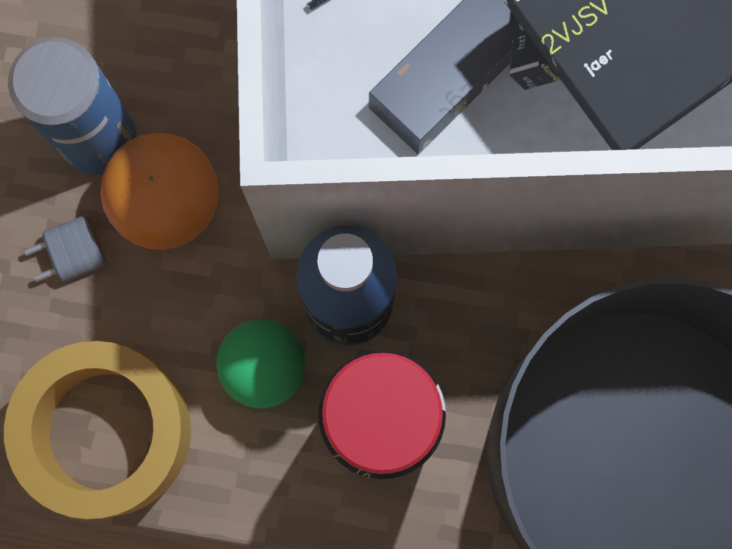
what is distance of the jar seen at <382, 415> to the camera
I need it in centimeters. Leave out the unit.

70.8

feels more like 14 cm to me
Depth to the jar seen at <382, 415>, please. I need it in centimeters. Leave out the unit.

70.8

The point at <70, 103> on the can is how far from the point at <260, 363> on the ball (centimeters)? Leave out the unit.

19.5

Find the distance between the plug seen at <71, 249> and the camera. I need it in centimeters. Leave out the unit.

85.8

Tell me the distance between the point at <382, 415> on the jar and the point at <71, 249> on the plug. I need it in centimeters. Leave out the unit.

26.8

